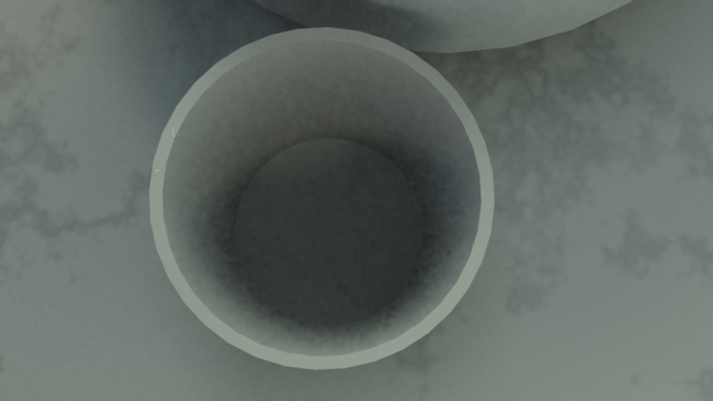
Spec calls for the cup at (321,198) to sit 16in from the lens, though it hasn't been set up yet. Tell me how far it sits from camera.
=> about 22.5in
